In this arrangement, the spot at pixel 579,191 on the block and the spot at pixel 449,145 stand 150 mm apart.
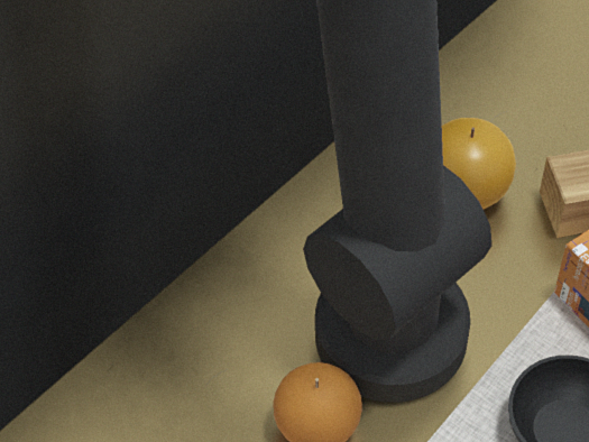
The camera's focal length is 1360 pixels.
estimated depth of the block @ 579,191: 1468 mm
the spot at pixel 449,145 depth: 1477 mm
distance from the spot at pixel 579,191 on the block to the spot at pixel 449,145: 150 mm
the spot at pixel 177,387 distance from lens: 1410 mm
